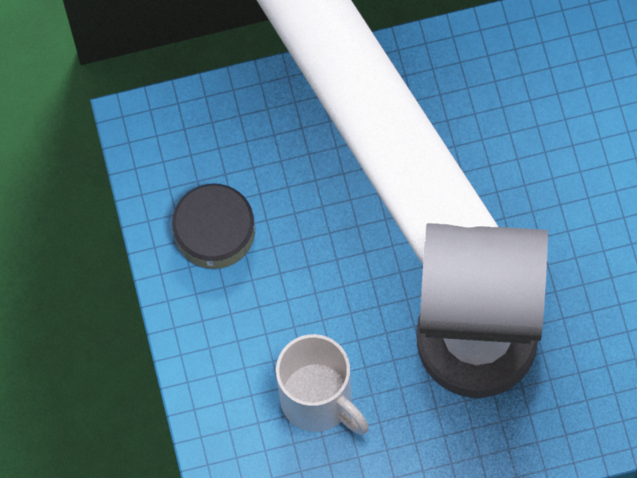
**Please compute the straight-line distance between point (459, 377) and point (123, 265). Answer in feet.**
3.1 ft

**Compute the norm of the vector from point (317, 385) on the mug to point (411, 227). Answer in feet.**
1.8 ft

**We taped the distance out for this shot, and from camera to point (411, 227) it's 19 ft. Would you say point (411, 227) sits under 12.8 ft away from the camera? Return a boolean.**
False

